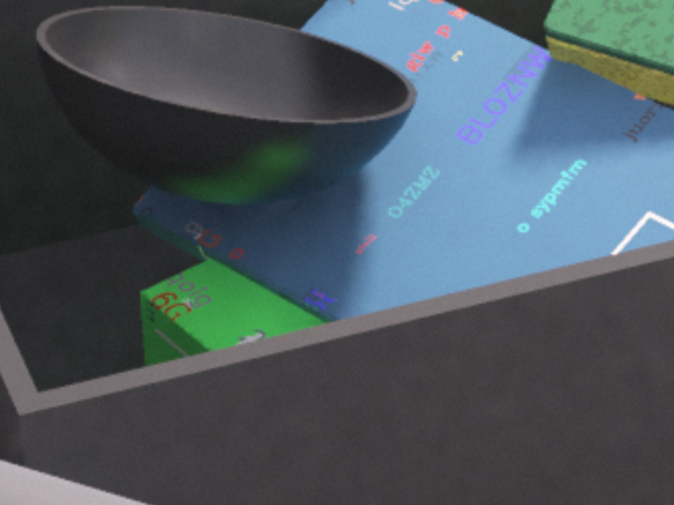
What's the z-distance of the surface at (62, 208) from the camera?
roughly 1.48 metres
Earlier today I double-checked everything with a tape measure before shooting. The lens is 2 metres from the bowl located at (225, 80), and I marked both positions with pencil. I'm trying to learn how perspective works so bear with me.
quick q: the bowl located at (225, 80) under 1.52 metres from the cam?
nope
